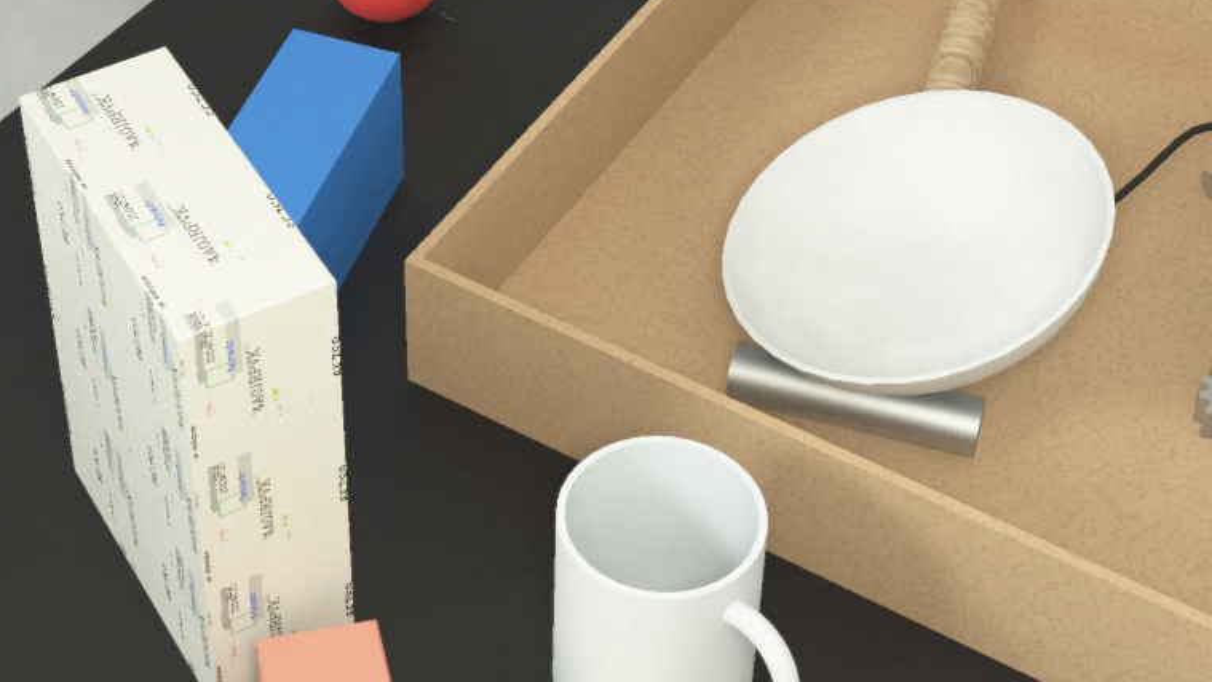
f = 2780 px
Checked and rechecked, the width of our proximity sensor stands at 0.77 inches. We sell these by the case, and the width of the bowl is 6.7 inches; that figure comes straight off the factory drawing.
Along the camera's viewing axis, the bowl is 49.5 inches out.
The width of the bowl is 6.7 inches.
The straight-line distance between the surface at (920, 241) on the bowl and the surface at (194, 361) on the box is 16.1 inches.
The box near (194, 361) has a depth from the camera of 38.8 inches.
